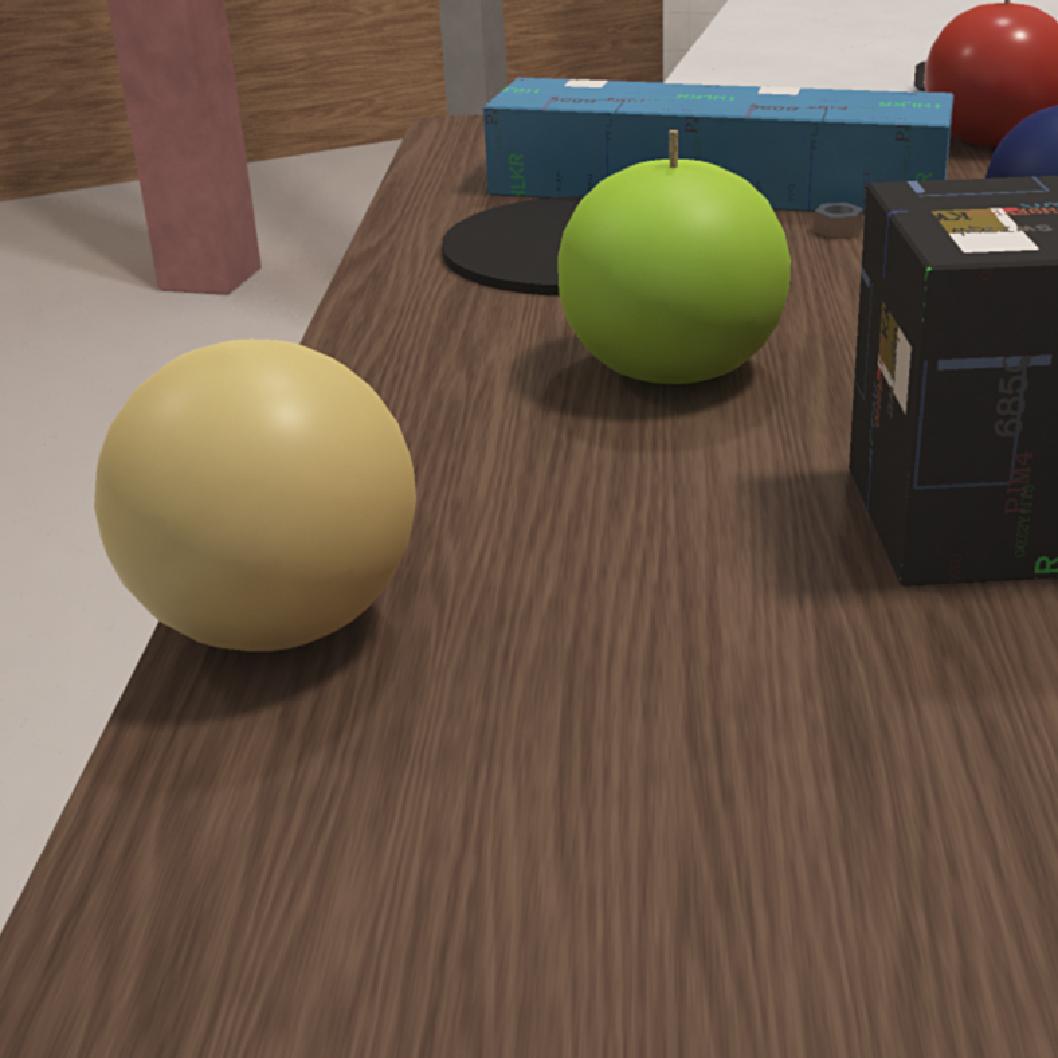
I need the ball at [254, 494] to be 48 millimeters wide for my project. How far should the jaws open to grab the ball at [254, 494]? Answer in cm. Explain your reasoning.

Depth ~ 31.1 cm
Edges: (95, 495), (415, 495)
Size in the image = 415 - 95 = 320 px
Focal length ~ 1520 px
Physical size = depth * size in the image / focal length = 31.1 * 320 / 1520 = 6.5 cm
